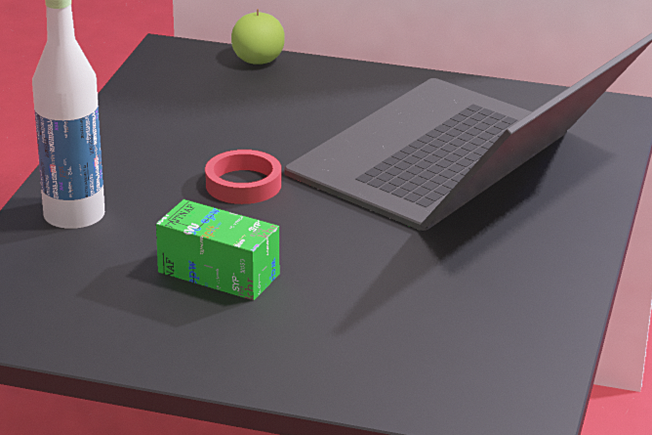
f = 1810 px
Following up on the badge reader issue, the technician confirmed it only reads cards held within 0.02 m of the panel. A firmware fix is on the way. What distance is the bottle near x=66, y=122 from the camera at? 2.14 m
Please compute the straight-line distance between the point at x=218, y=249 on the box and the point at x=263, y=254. 0.05 m
